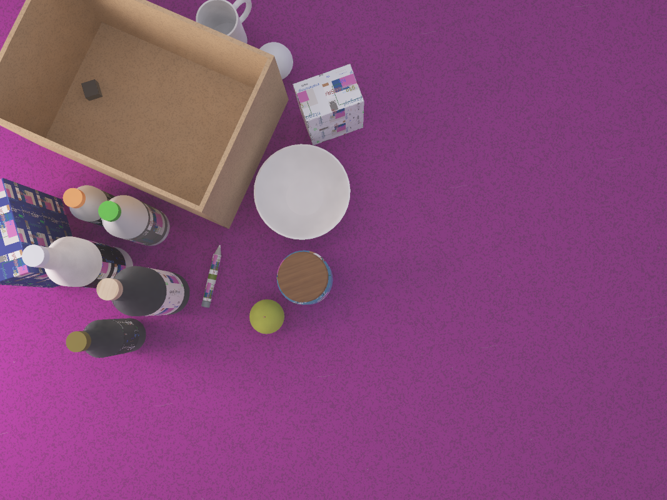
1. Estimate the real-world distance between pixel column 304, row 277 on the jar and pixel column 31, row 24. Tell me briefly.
Just about 57.9 cm.
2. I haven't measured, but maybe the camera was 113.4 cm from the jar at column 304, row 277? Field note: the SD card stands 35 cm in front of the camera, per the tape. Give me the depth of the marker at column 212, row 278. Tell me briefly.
122 cm, roughly.
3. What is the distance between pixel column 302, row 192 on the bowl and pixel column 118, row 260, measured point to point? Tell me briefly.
33.6 cm
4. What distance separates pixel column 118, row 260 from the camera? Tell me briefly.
Its depth is about 116.8 cm.
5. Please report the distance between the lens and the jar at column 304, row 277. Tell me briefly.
Looks like 111.1 cm.
